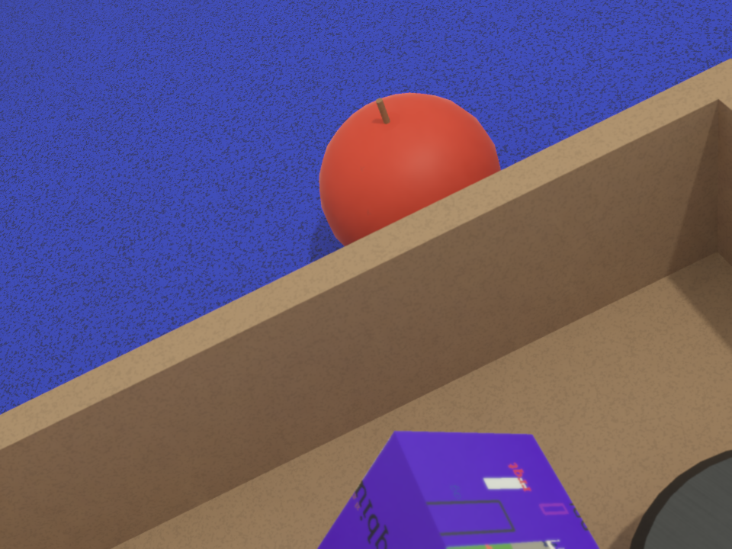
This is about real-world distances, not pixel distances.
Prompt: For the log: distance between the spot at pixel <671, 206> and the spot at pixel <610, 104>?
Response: 10.9 cm

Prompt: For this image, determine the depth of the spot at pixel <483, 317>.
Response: 29 cm

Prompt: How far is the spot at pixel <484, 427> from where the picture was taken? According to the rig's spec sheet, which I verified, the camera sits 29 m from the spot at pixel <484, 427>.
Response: I think there's been a mix-up: it looks like 29.3 cm, not 29 m.

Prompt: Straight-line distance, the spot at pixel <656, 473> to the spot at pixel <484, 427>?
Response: 5.8 cm

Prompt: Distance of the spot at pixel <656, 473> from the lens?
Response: 26.5 cm

